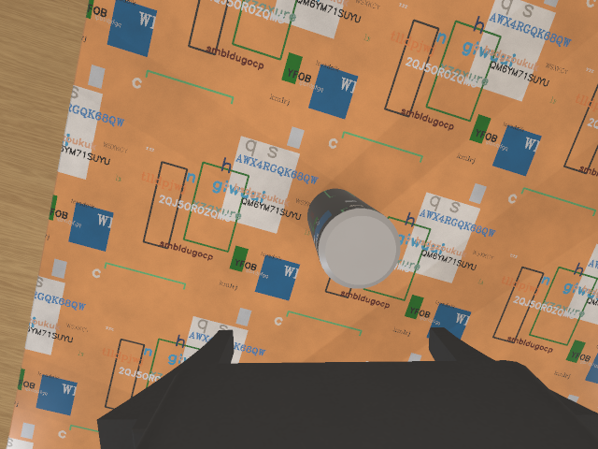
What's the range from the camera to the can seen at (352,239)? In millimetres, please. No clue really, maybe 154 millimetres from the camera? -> 243 millimetres.
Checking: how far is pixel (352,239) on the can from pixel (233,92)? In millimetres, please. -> 193 millimetres.
